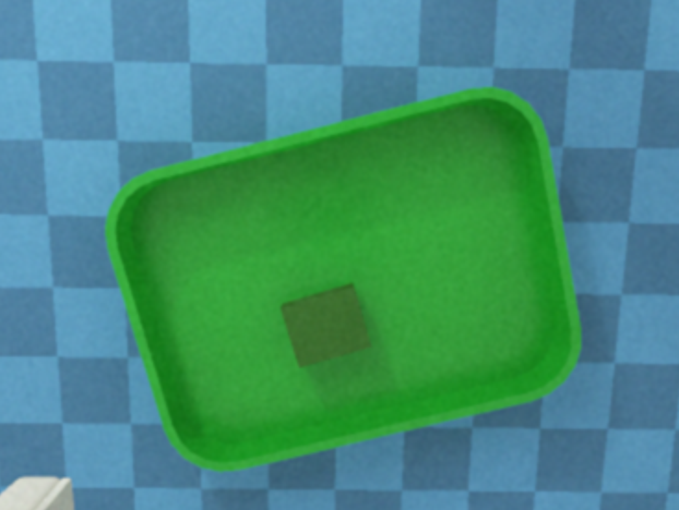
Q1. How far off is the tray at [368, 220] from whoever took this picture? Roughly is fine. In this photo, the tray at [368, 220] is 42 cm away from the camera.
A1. 42 cm

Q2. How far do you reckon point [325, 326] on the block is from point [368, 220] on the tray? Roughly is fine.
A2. 7 cm

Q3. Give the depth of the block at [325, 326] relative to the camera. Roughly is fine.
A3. 41 cm

